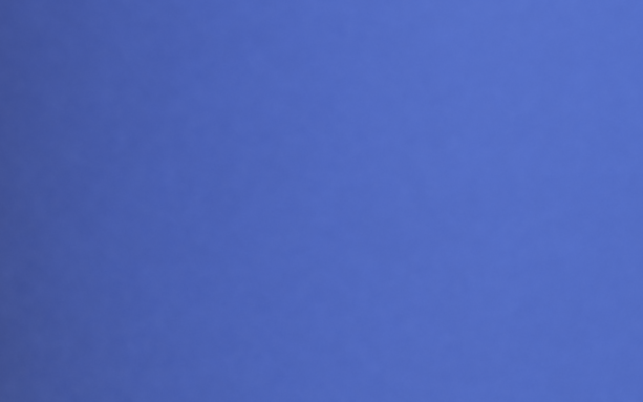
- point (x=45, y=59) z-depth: 152 mm
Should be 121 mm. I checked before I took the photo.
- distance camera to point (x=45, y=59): 121 mm
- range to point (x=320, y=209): 120 mm
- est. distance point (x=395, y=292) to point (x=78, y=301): 24 mm
